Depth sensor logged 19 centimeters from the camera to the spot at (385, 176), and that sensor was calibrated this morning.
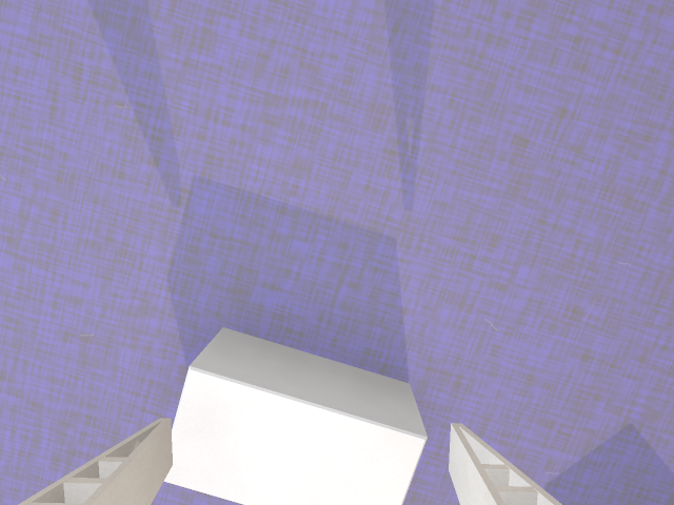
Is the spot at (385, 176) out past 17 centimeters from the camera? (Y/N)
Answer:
Y
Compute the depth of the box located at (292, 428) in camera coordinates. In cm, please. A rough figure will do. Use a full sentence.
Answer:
The distance between the lens and the box located at (292, 428) is 16 centimeters.
